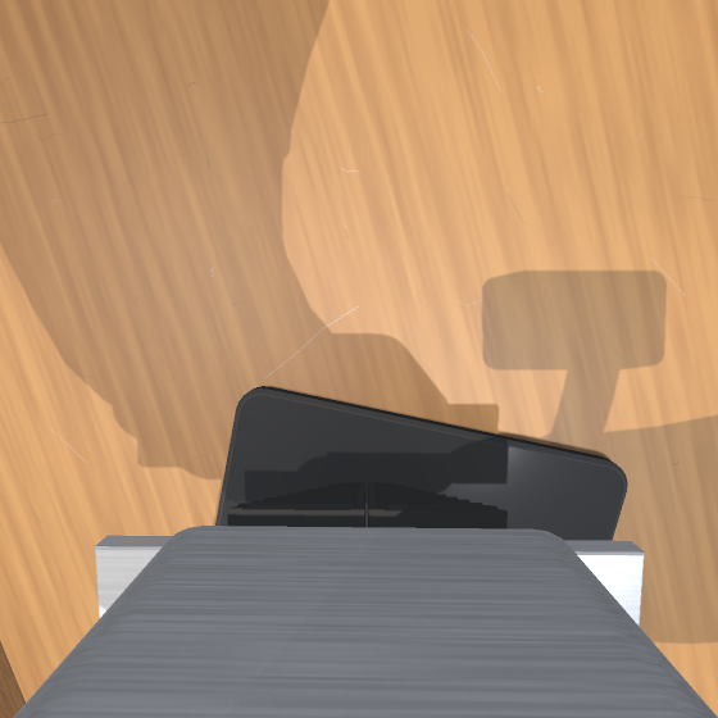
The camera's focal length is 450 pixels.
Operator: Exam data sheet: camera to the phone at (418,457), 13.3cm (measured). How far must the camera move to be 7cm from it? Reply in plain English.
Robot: It works out to 6.3cm.
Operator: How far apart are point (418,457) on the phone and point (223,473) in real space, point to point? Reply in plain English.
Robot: From point (418,457) on the phone to point (223,473) it is 6.1cm.
